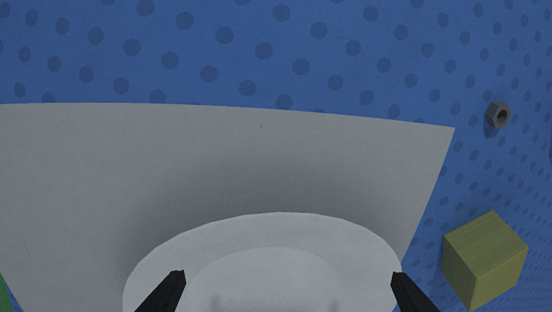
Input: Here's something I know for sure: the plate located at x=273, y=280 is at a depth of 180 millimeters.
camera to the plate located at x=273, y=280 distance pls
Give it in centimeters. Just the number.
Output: 18
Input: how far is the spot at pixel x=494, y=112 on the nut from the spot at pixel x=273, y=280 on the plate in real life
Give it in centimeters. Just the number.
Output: 16
